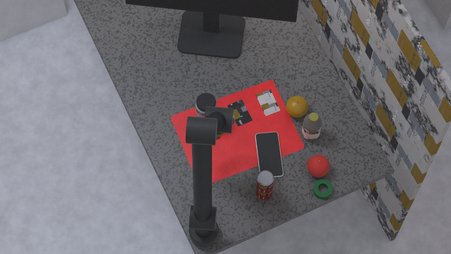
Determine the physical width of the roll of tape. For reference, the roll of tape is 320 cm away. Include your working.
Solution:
Distance from the camera ≈ 320.0 cm (as stated)
Edges: (313, 189), (332, 189)
Span in the image = 332 − 313 = 19 px
Focal length ≈ 1000 px
Real span = distance from the camera × span in the image / focal length = 320.0 × 19 / 1000 = 6.1 cm
